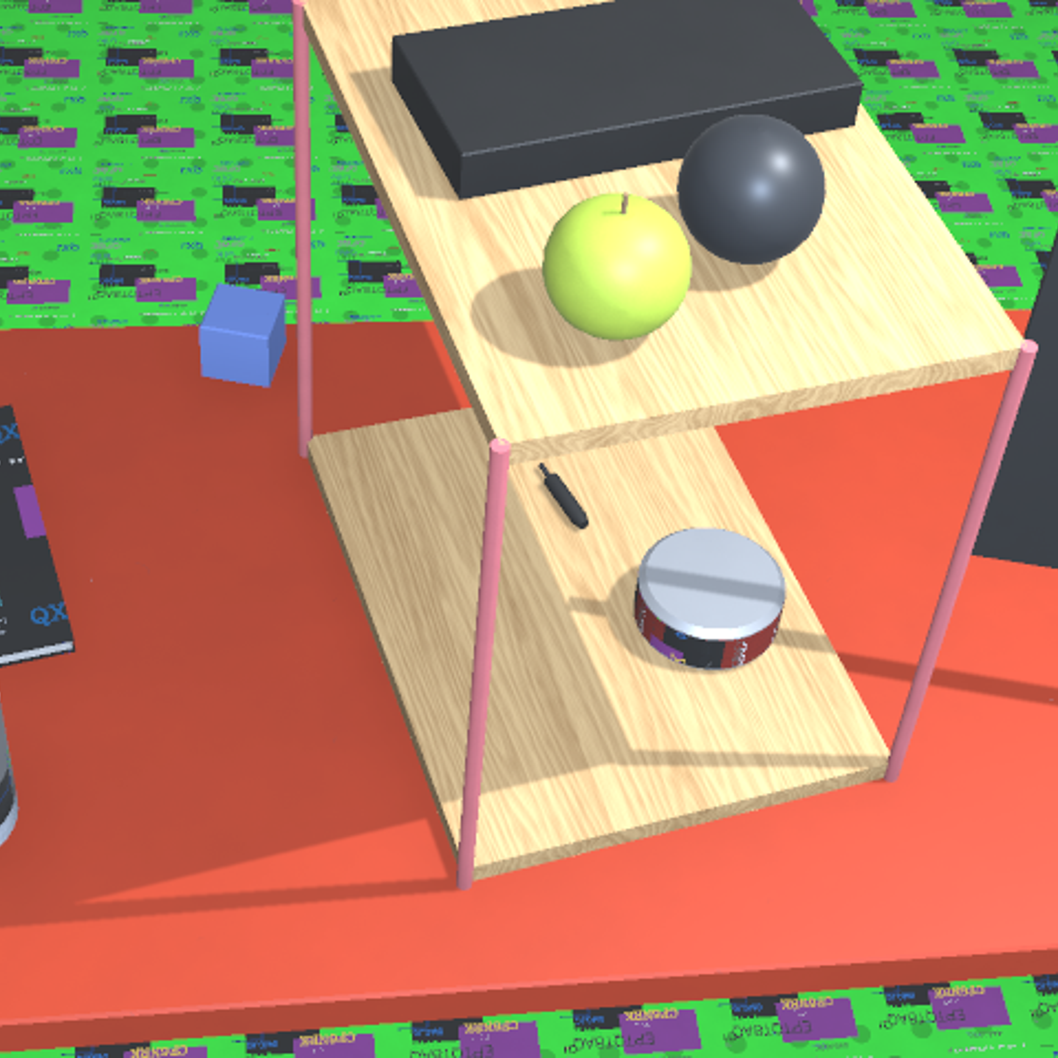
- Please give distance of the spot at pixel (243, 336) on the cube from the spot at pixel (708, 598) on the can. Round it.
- ~34 cm
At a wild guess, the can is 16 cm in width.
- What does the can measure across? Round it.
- Somewhere near 8 cm.
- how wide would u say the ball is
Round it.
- Something like 6 cm.
